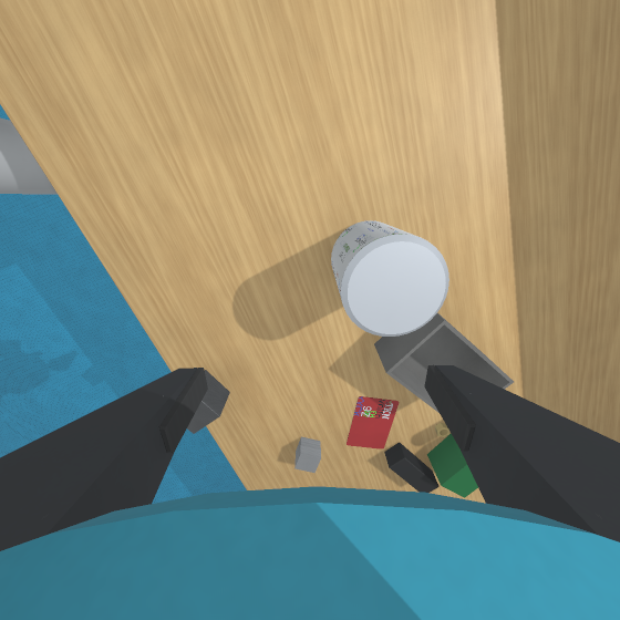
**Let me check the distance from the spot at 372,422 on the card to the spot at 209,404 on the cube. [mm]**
Somewhere around 211 millimeters.

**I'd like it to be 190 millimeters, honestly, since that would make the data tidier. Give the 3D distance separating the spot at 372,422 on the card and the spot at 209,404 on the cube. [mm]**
My estimate is 211 millimeters.

